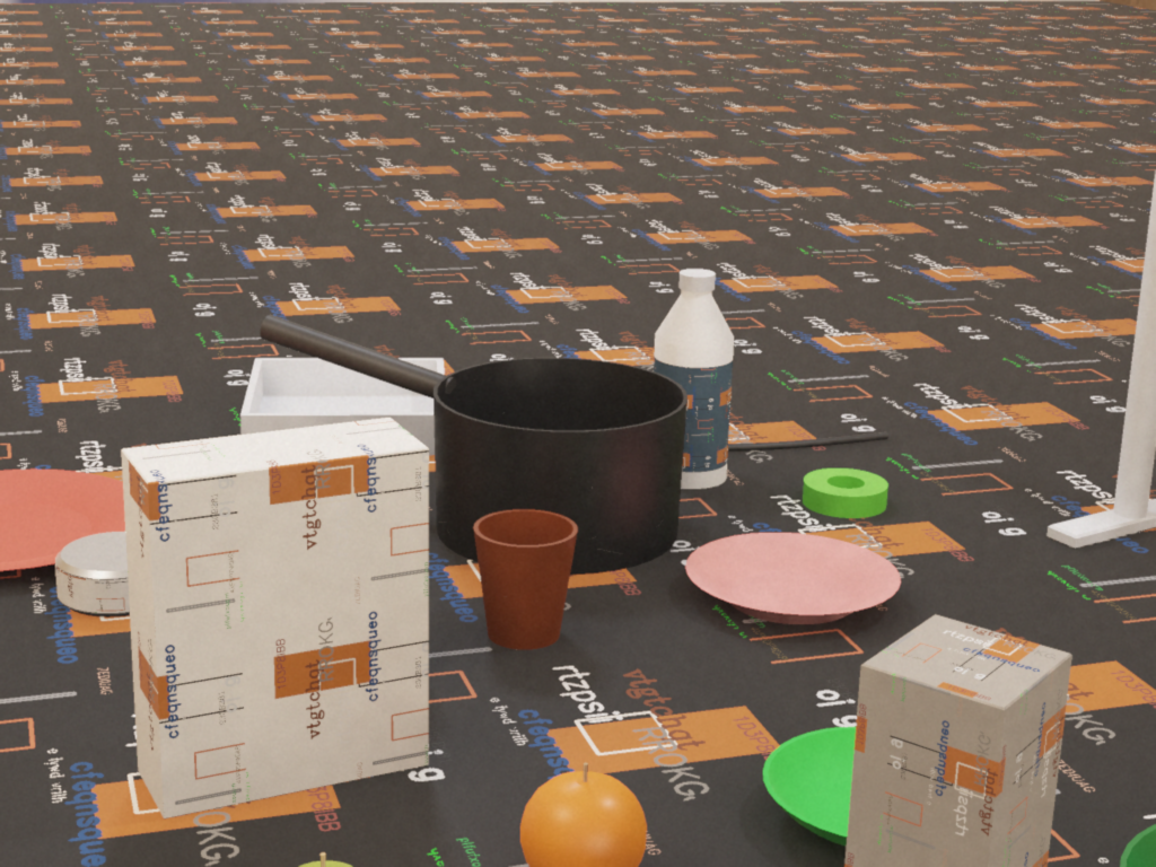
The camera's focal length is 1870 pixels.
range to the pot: 1386 mm.
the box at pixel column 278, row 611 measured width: 168 mm.
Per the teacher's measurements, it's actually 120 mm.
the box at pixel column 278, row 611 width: 120 mm.
